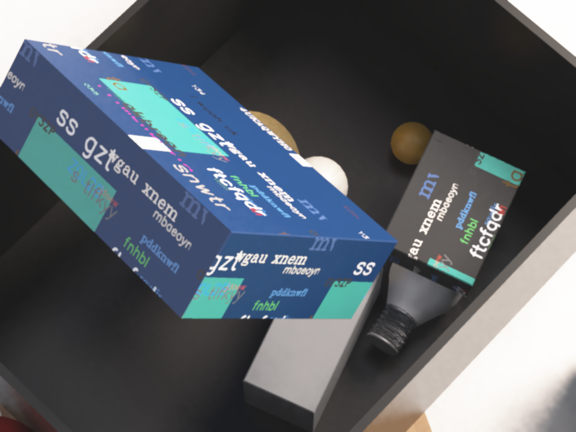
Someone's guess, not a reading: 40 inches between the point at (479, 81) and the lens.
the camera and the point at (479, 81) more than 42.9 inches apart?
yes
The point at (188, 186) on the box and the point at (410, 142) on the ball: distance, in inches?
~12.9 inches
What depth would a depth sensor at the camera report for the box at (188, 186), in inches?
~41.3 inches
